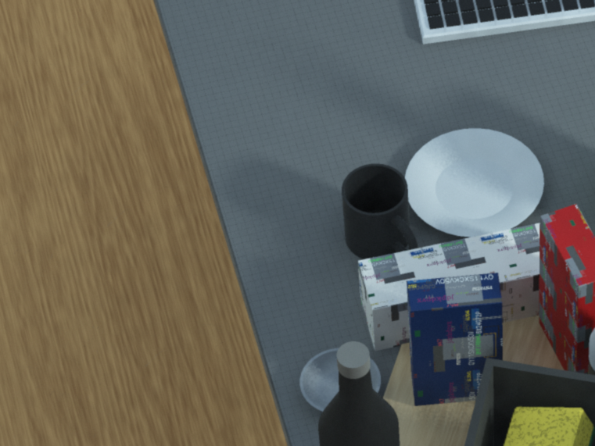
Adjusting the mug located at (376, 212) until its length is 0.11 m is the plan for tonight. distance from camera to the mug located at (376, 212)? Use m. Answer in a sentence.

That's 3.29 m.

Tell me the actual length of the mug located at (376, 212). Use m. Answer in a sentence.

My estimate is 0.1 m.

